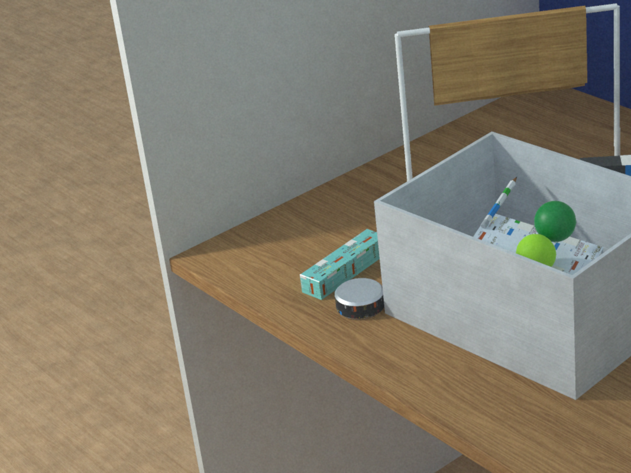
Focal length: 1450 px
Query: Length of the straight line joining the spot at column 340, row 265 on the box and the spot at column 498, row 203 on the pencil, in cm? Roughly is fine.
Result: 31 centimetres
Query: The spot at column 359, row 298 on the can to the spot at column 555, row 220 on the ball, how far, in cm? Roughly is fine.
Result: 37 centimetres
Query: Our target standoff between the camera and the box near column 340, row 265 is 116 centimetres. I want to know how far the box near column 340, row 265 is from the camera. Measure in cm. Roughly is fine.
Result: 255 centimetres
